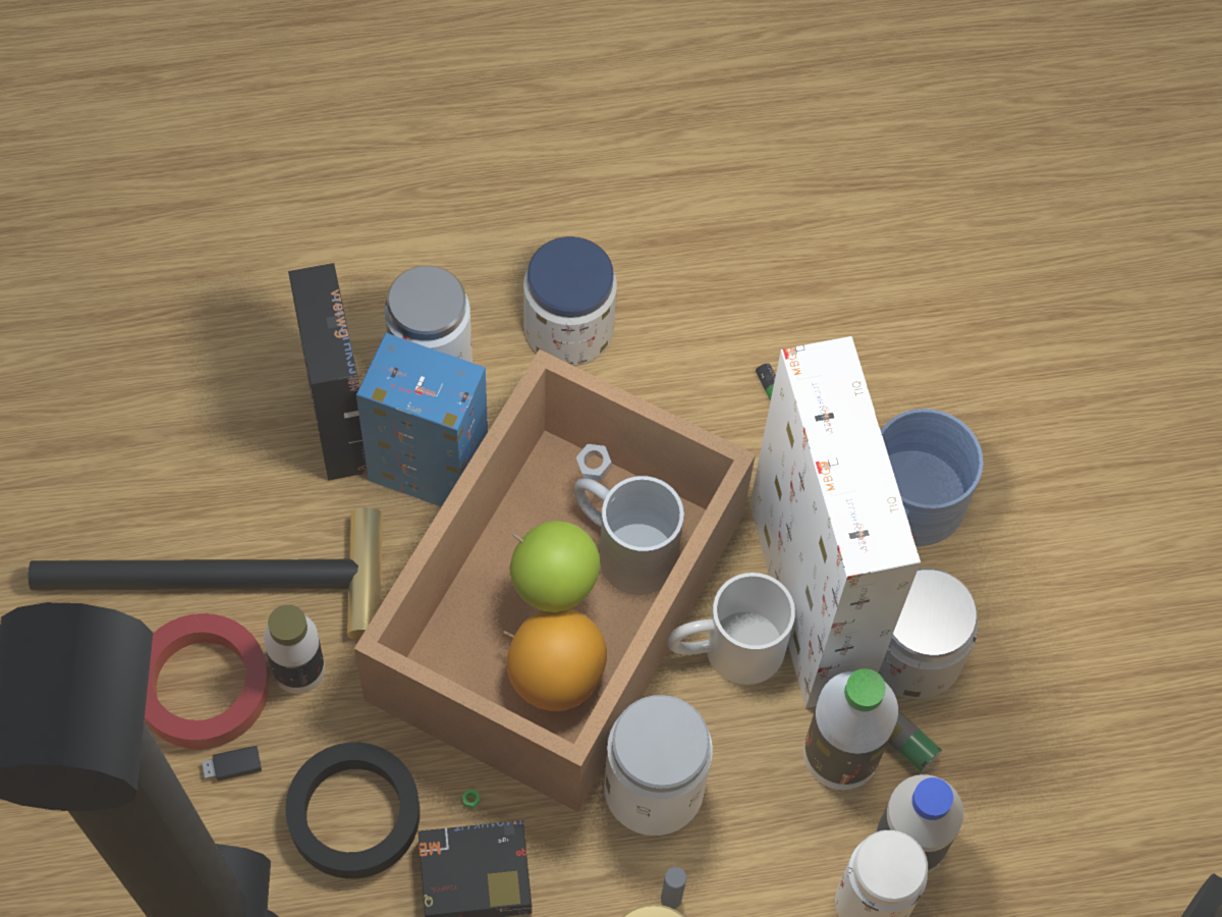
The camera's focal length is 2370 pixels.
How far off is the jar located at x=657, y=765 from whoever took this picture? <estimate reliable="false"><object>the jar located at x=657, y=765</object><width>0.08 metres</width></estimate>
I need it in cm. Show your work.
Real span ≈ 8.0 cm
Opposite edges: (606, 759), (708, 771)
Span in pixels = √((708 − 606)² + (771 − 759)²) = 103 px
Distance = focal length × real span ÷ span in pixels = 2370 × 8.0 ÷ 103 = 184.1 cm
